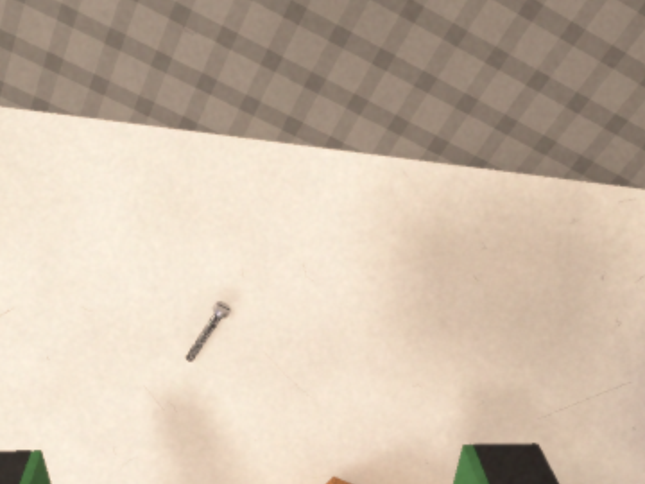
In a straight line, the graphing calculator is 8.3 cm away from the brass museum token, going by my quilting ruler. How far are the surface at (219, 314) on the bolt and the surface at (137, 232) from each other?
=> 3.4 cm.
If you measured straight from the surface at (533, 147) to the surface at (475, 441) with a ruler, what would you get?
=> 10.6 cm.
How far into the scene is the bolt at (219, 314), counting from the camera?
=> 18 cm.
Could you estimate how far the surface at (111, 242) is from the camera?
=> 17.3 cm.
